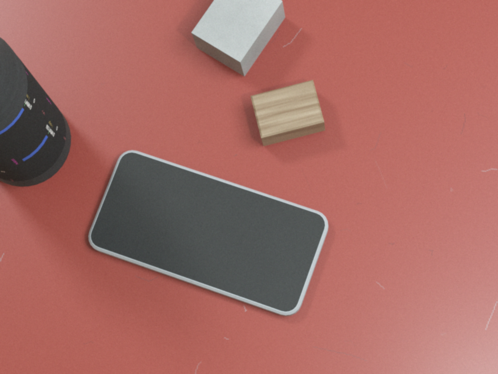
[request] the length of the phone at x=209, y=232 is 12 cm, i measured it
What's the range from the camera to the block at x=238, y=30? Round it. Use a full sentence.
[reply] The camera is separated from the block at x=238, y=30 by 67 cm.
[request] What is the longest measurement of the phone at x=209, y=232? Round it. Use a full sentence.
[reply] Along its longest axis, the phone at x=209, y=232 measures 12 cm.
